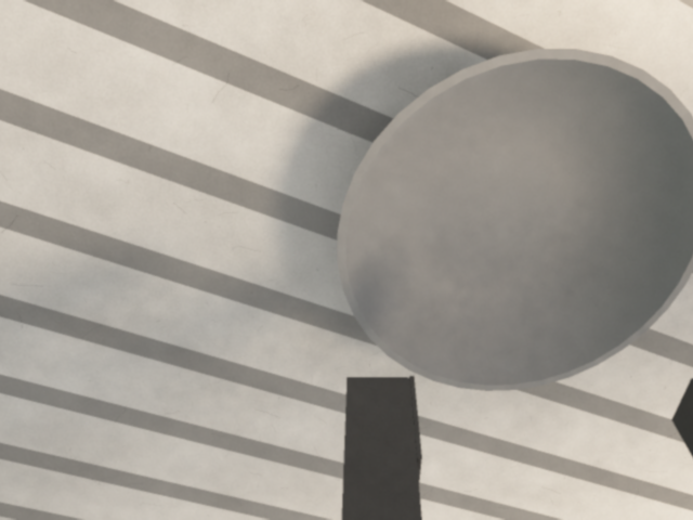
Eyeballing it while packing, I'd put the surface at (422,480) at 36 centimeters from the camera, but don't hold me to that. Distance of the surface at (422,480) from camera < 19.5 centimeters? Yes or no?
No
